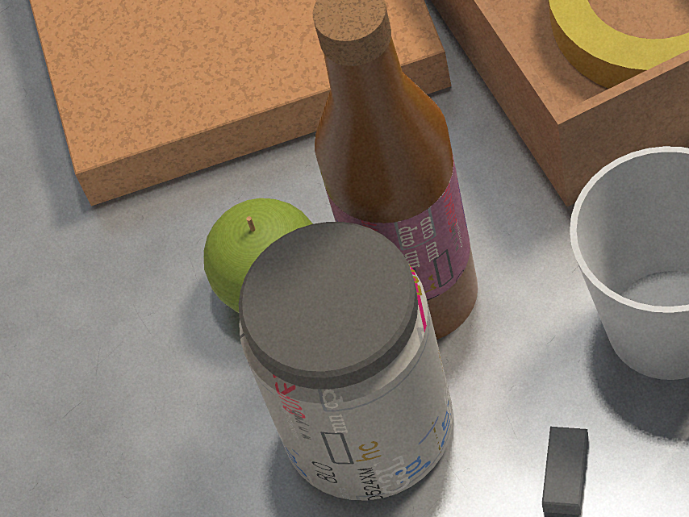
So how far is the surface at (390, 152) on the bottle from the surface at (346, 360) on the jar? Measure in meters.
~0.092 m
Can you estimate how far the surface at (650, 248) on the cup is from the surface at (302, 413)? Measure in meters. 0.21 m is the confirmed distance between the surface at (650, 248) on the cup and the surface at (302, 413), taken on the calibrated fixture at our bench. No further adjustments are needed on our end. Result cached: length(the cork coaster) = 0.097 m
Straight line: 0.21 m.
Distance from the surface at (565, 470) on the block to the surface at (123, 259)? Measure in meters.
It comes to 0.268 m.
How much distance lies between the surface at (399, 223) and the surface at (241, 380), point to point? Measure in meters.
0.15 m
